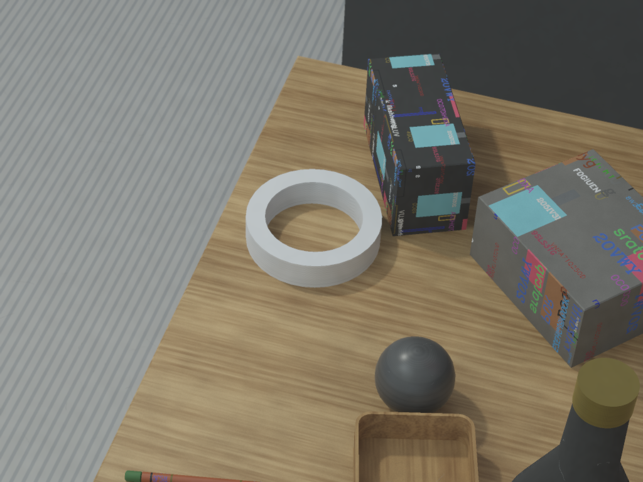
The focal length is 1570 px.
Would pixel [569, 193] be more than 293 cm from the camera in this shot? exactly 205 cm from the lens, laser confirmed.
No.

